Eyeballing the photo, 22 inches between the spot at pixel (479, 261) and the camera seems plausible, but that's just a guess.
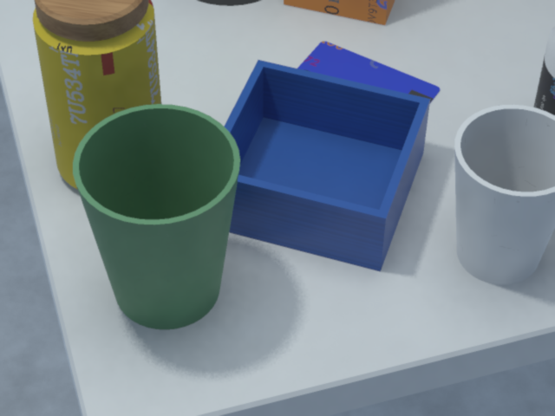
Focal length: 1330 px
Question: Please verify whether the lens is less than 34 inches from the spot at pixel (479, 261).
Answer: Yes.

